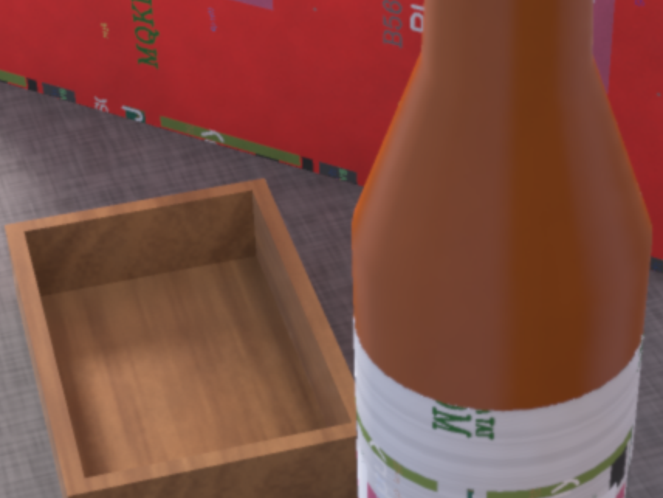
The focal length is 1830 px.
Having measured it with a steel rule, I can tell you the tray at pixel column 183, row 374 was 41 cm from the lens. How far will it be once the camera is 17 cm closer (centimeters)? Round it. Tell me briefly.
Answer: Going by the figure you gave, it's 24 cm.
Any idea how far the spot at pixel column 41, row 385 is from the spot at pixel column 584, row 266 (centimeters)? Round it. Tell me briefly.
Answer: Straight line: 16 cm.
